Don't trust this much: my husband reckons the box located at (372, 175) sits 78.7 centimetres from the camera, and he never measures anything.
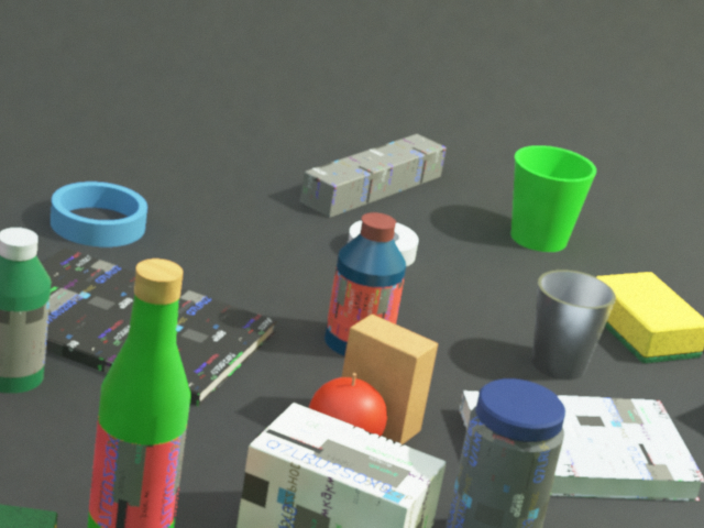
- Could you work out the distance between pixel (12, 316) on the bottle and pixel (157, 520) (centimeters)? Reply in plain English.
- It comes to 25.6 centimetres.
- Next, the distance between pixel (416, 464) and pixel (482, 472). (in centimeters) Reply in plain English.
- It's about 4.8 centimetres.
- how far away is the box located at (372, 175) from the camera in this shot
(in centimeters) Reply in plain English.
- I'd say 178.9 centimetres.
